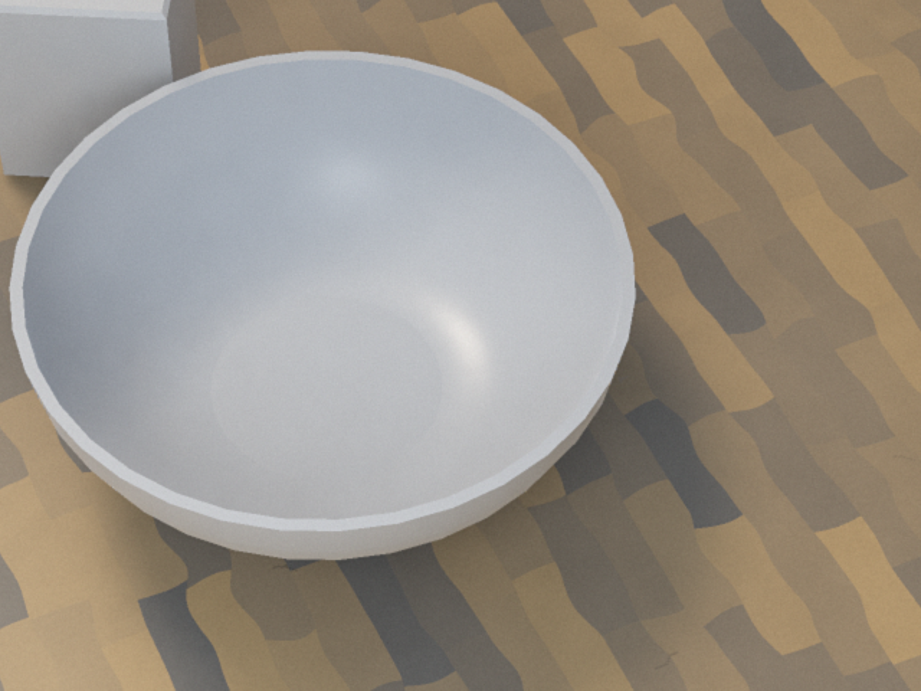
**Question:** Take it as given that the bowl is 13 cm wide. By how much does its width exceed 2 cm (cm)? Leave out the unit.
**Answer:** 11

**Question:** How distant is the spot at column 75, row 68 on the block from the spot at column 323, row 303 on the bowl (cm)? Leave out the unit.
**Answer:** 8

